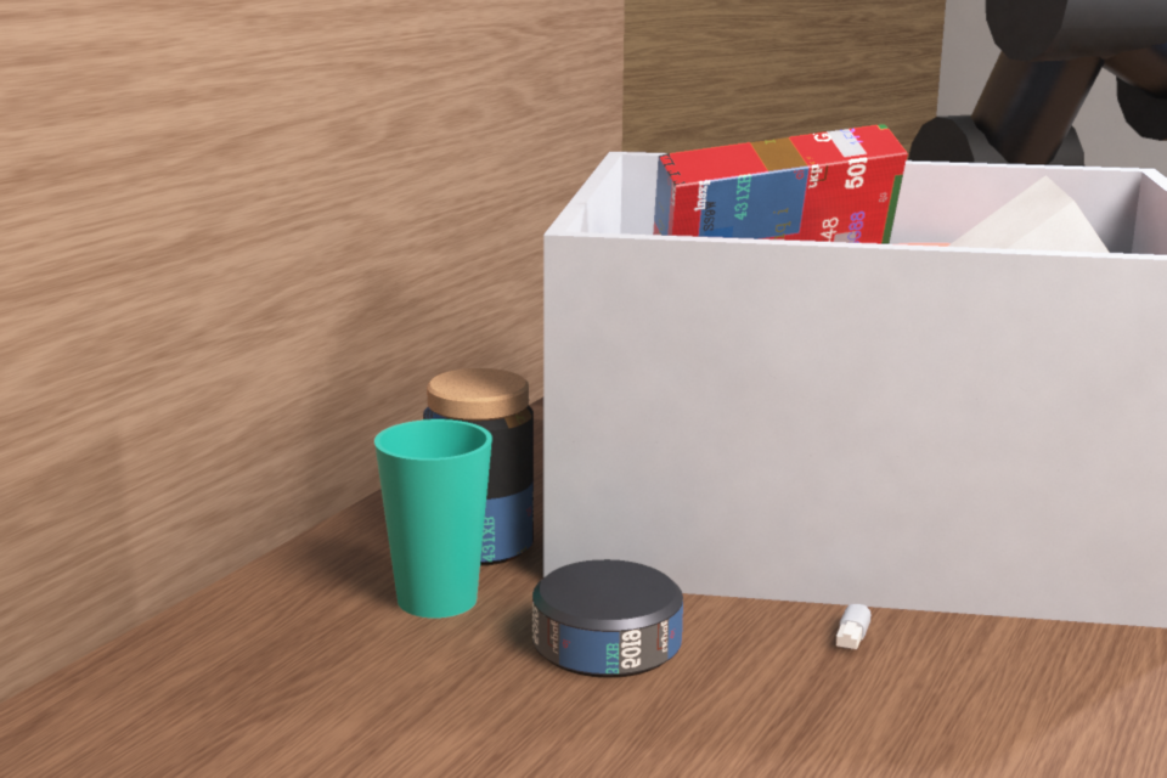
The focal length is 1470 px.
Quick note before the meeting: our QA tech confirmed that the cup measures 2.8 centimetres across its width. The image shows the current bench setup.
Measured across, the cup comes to 2.8 centimetres.
